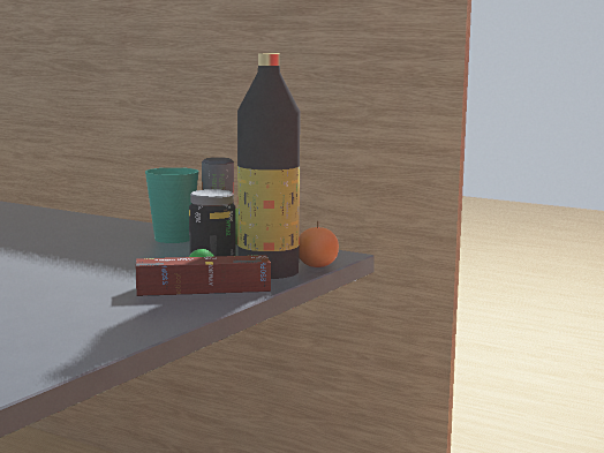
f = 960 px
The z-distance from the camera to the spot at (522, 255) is 4.46 m.
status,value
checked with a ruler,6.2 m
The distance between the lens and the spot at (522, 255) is 6.2 m.
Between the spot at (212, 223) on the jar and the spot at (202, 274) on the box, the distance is 0.21 m.
